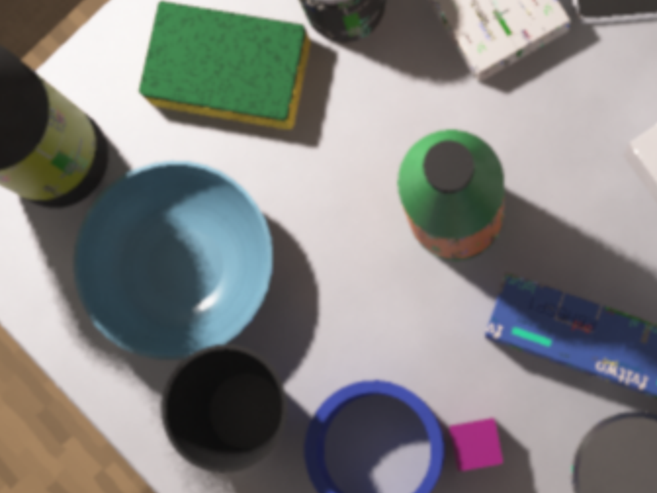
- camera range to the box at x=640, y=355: 40 inches
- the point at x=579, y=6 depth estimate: 42 inches
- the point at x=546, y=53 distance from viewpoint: 43 inches
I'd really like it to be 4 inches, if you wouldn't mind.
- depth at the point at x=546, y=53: 43 inches
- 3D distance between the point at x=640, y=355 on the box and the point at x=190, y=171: 13 inches
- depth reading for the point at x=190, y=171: 42 inches
